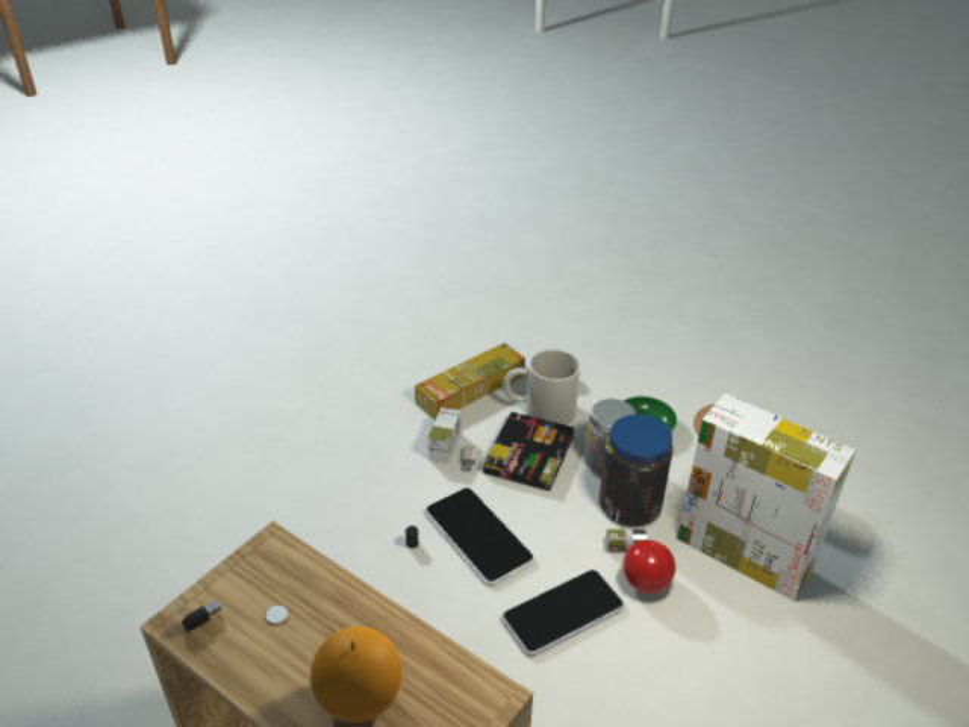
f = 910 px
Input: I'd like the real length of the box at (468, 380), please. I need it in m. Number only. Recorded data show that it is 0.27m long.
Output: 0.27
